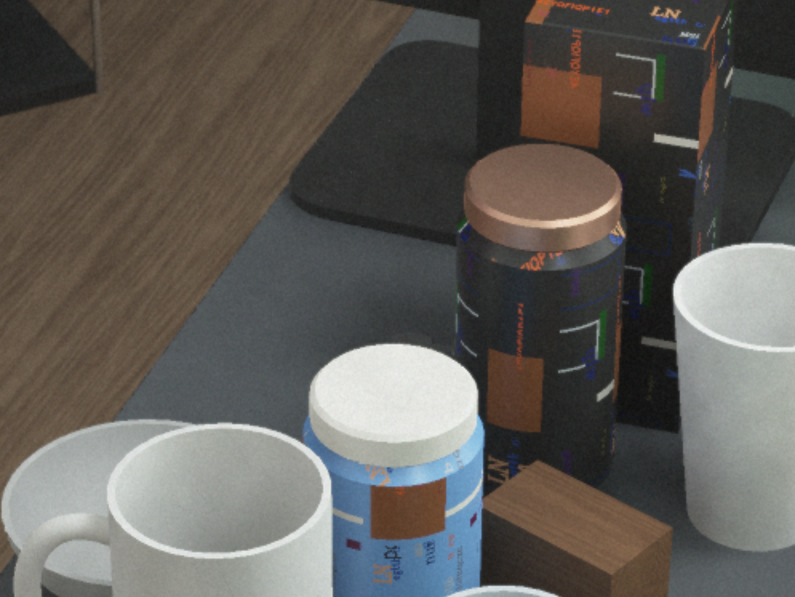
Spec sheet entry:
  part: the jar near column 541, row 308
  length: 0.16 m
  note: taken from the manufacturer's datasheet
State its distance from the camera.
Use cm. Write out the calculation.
Actual size: about 16.0 cm (given)
Edge pixels: (537, 459), (543, 144)
Apparent size = sqrt((543 - 537)^2 + (459 - 144)^2) = 315 px
Focal length: about 3140 px
Distance = focal length * actual size / apparent size = 3140 * 16.0 / 315 = 159.5 cm
